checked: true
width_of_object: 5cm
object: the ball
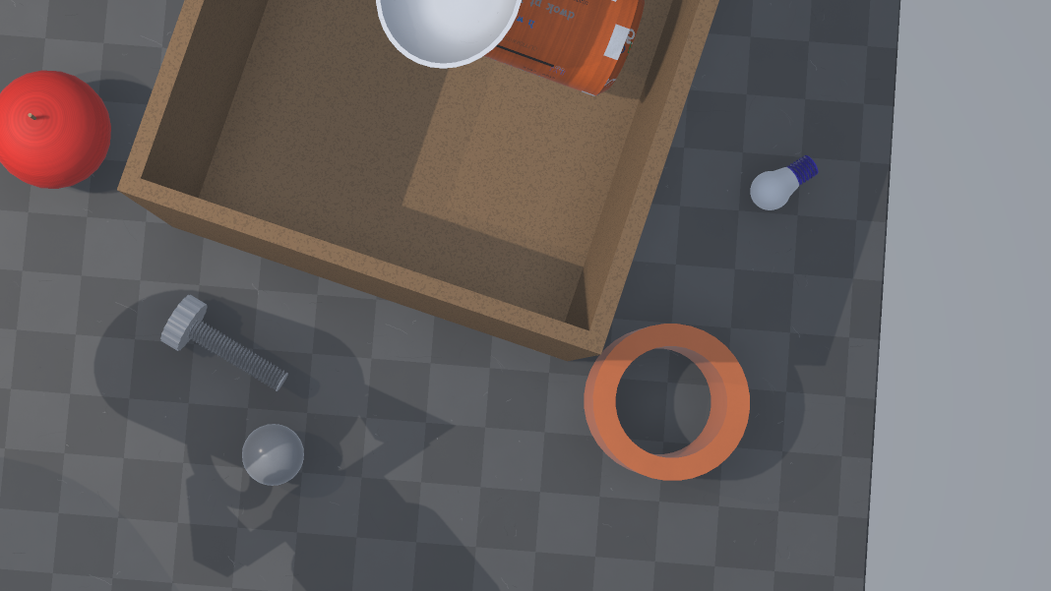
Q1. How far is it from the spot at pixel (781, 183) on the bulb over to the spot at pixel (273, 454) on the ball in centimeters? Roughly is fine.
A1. Roughly 49cm.

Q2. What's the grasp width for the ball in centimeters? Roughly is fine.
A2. 5cm.

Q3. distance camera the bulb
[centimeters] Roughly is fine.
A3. Roughly 107cm.

